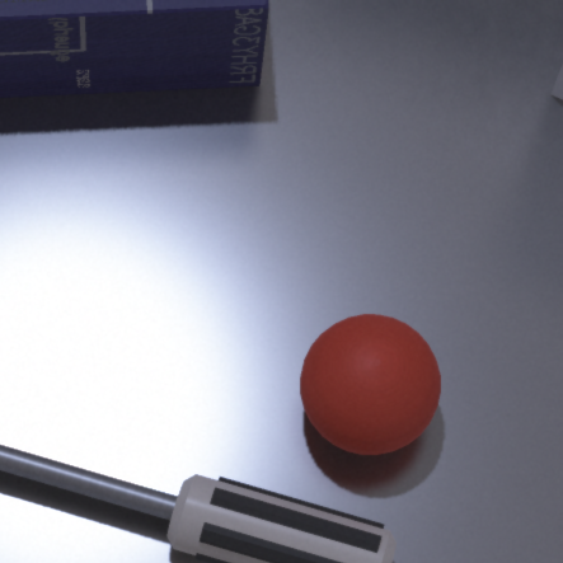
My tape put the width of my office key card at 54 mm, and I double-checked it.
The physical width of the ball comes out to 42 mm.
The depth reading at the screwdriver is 758 mm.
